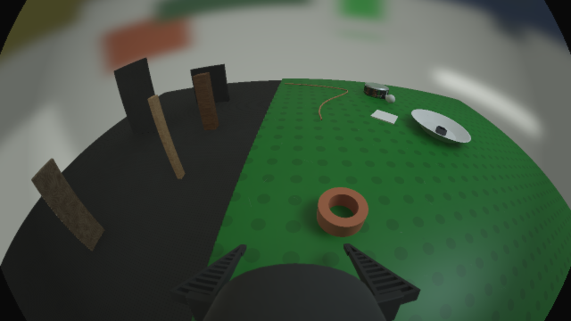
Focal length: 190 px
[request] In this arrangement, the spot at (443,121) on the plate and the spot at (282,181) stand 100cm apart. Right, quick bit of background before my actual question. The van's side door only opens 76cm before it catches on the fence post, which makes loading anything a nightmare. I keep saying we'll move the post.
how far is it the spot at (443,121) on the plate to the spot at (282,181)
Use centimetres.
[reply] 100 cm
